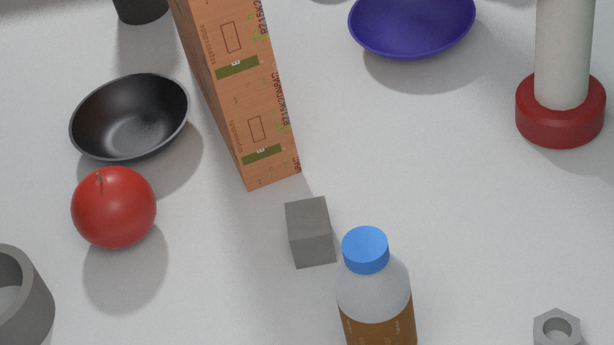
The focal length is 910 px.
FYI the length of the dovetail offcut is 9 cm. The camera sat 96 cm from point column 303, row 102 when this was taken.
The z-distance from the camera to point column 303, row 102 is 96 cm.
